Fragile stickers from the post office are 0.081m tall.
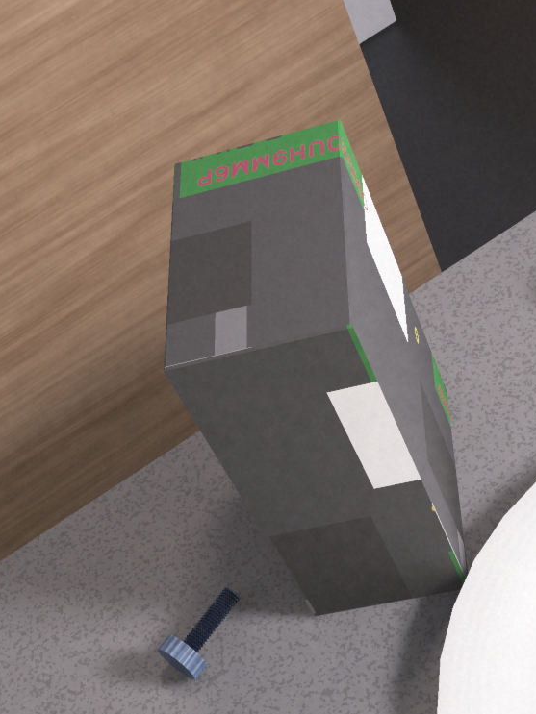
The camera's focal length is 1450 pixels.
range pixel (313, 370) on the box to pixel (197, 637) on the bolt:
0.159m
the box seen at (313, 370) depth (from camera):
0.456m
